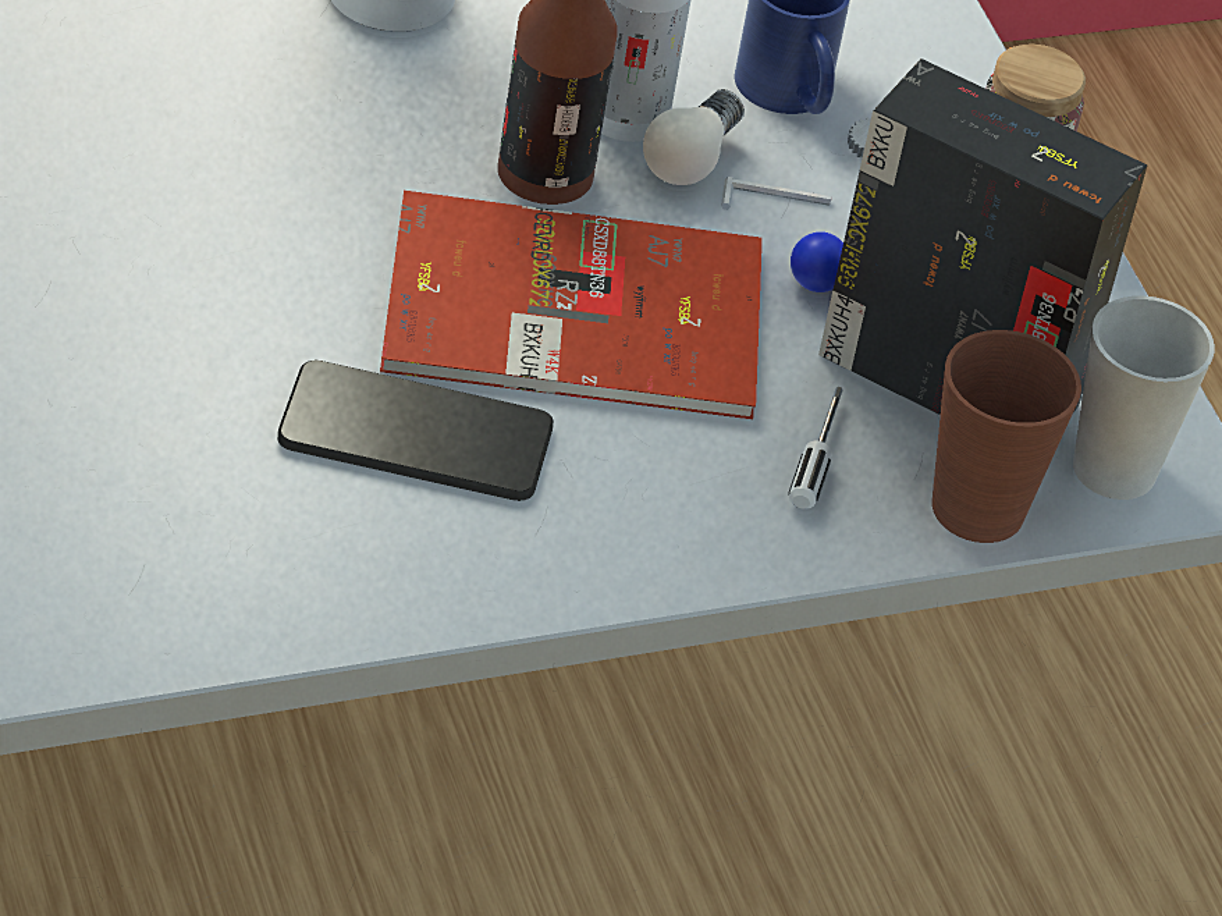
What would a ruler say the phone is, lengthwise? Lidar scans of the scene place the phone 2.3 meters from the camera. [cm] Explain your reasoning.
Depth ≈ 230.0 cm, as given
Opposite edges: (289, 401), (543, 458)
Size in the image = √((543 − 289)² + (458 − 401)²) = 260 px
Focal length ≈ 4150 px
True size = depth × size in the image / focal length = 230.0 × 260 / 4150 = 14.4 cm
